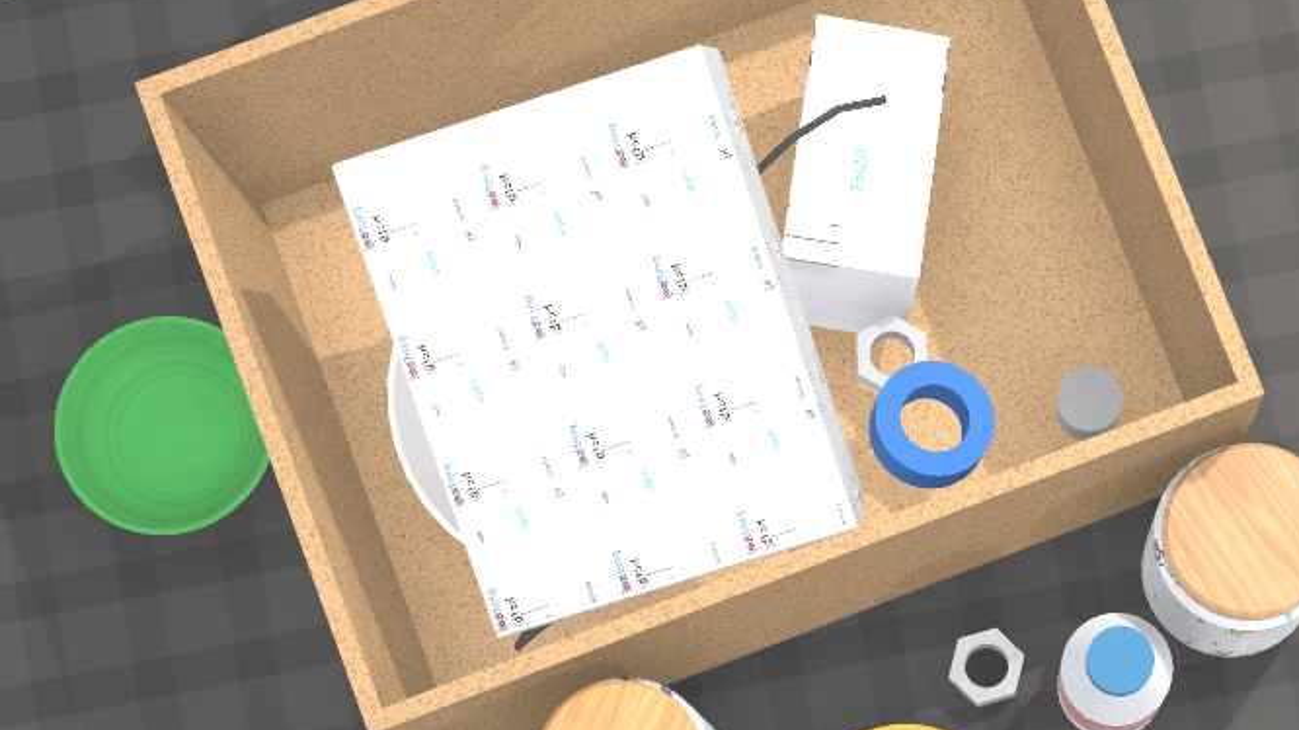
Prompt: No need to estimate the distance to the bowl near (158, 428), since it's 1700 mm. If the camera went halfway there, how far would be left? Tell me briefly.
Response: That comes to 850 mm.

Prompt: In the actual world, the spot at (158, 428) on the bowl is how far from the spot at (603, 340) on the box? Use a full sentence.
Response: The vector from the spot at (158, 428) on the bowl to the spot at (603, 340) on the box has a length of 390 mm.

